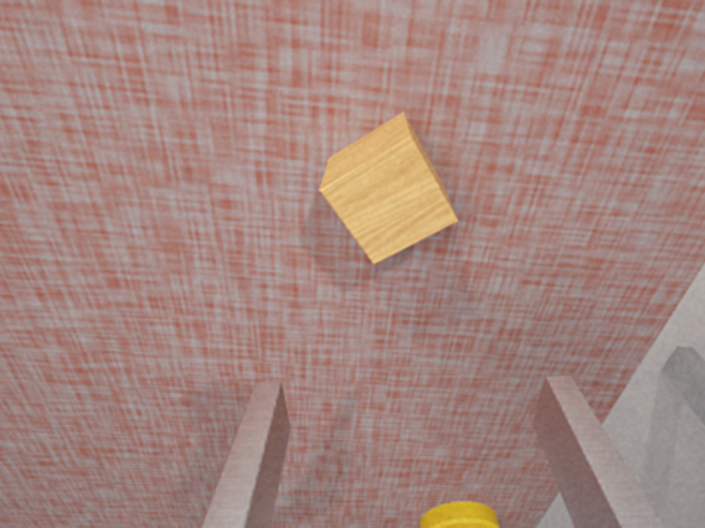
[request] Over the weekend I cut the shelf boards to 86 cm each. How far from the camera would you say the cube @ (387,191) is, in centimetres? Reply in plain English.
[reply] The cube @ (387,191) sits about 18.6 cm away.
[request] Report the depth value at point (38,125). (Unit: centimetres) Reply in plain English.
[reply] It's about 22.8 cm away.
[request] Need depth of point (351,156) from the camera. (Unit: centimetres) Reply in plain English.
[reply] About 20.3 cm from the camera.
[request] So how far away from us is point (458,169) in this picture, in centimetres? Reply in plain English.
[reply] It's 22.9 cm away.
